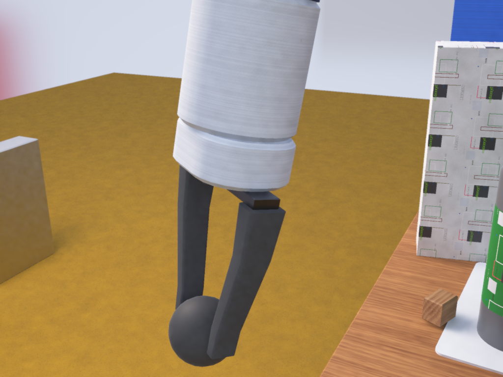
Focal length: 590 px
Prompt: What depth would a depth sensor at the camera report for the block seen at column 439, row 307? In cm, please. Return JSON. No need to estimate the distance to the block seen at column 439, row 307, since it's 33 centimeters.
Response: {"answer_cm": 33}

